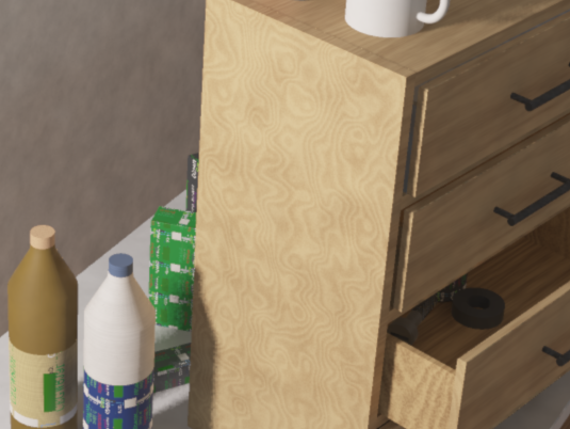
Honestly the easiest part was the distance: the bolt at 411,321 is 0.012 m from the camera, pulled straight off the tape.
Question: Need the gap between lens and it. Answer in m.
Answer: About 2.17 m, going by the photo. Is 0.012 m a typo?

